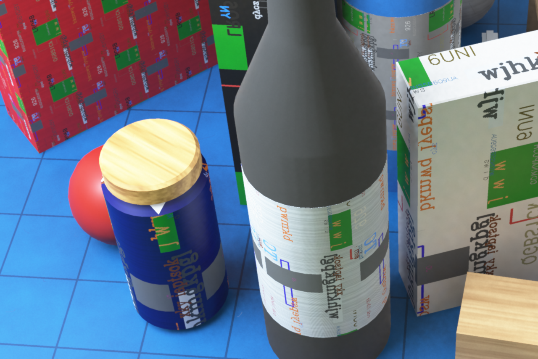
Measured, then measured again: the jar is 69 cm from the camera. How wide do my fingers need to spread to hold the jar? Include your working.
Depth ≈ 69.0 cm (as stated)
Opposite edges: (115, 237), (215, 210)
Span in pixels = √((215 − 115)² + (237 − 210)²) = 104 px
Focal length ≈ 1200 px
True span = depth × span in pixels / focal length = 69.0 × 104 / 1200 = 6.0 cm
